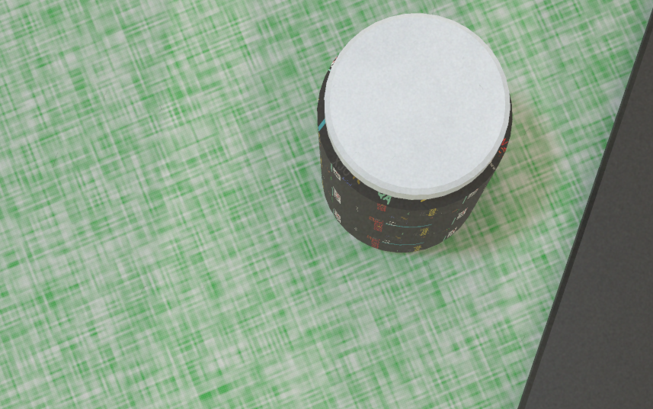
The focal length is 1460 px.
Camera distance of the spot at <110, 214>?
68 cm

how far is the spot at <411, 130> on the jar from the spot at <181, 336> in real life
19.3 cm

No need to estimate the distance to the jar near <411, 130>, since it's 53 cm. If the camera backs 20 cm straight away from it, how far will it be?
73 cm

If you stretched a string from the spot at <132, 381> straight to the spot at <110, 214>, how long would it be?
7.8 cm

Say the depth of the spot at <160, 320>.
67.4 cm

